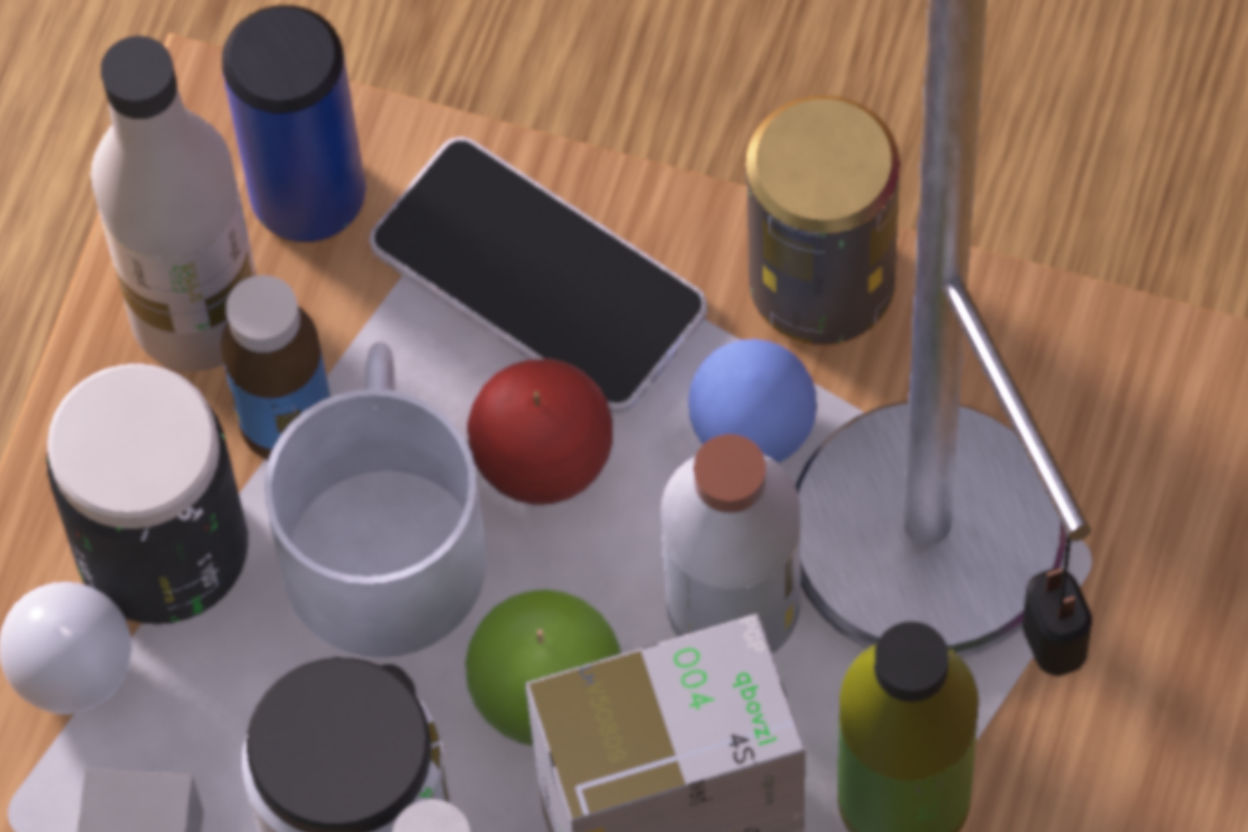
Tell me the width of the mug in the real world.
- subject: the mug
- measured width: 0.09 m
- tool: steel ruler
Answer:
0.09 m
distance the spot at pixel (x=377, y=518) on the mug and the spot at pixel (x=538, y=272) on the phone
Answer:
~0.13 m
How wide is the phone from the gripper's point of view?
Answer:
~0.07 m
